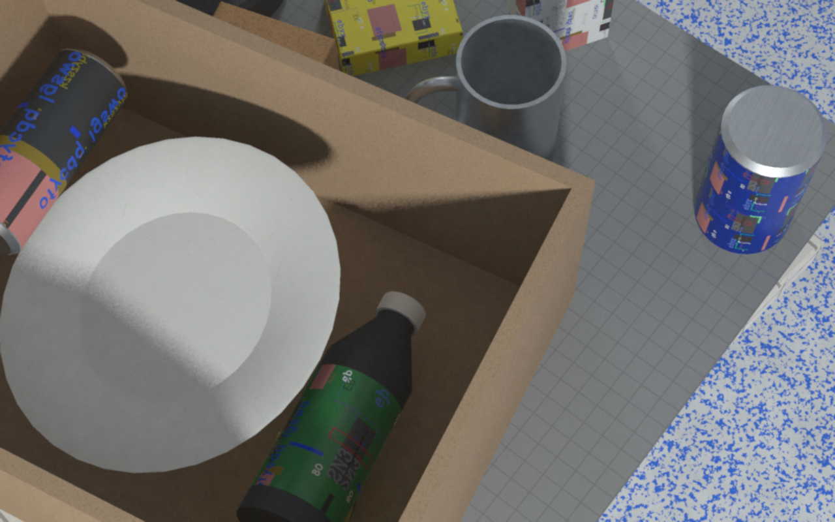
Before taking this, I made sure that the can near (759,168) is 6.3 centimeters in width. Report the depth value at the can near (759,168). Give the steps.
Physical span = 6.3 cm (from the question)
Edge pixels: (712, 148), (804, 191)
Span in pixels = sqrt((804 - 712)**2 + (191 - 148)**2) = 102 px
Focal length ~ 1500 px
Distance = focal length * physical span / span in pixels = 1500 * 6.3 / 102 = 92.6 cm
